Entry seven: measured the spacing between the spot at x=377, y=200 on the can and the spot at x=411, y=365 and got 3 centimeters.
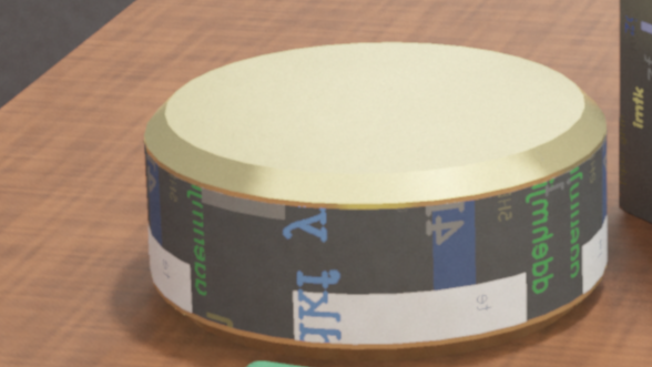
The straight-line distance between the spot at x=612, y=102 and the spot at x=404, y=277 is 14.5 centimeters.
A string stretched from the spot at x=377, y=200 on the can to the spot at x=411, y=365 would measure 3 centimeters.
